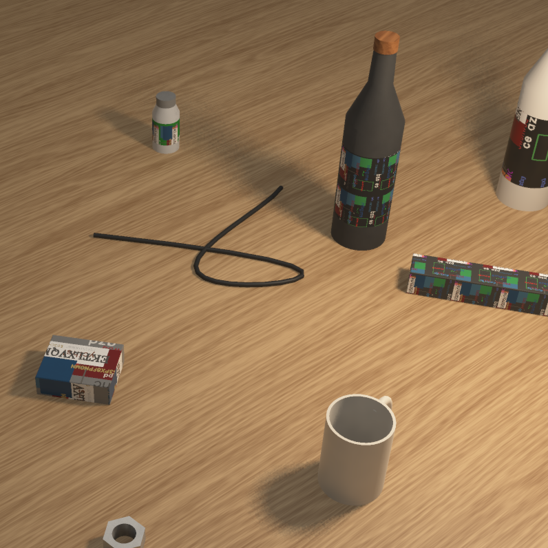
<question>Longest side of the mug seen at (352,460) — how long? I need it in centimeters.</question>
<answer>My estimate is 11.6cm.</answer>
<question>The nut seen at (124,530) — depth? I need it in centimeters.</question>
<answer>Approximately 106.2cm.</answer>
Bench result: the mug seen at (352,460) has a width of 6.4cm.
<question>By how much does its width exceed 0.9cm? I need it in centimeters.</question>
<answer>That comes to 5.5cm.</answer>
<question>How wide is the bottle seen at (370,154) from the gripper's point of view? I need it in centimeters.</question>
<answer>6.9cm wide.</answer>
